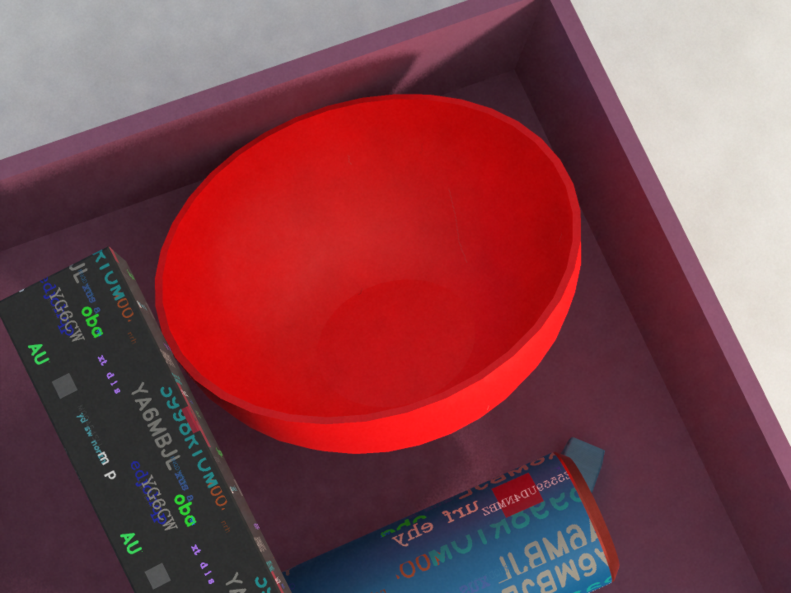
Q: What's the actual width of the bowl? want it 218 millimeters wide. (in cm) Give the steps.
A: Distance ≈ 58.8 cm
Edge pixels: (156, 273), (578, 273)
Apparent size = 578 − 156 = 422 px
Focal length ≈ 1590 px
Physical size = distance × apparent size ÷ focal length = 58.8 × 422 ÷ 1590 = 15.6 cm
